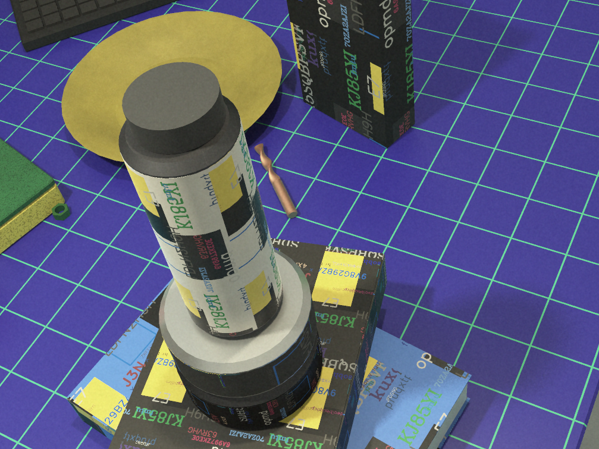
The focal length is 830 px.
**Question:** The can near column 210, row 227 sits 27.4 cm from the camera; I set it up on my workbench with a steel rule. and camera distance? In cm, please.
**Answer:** 27.4

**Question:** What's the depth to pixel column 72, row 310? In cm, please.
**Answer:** 47.5

